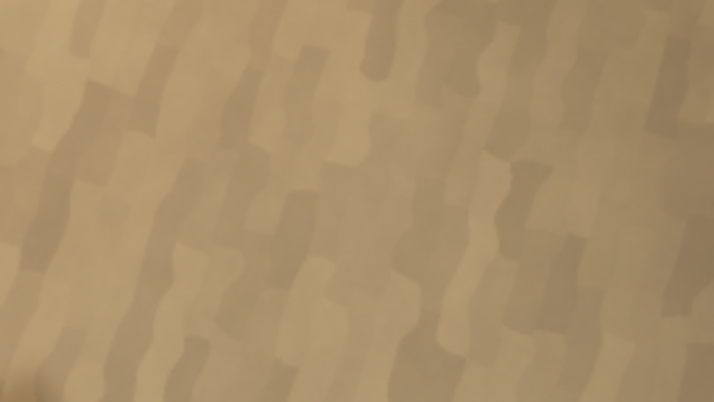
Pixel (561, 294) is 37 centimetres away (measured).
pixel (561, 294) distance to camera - 37 centimetres
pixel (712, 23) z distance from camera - 38 centimetres
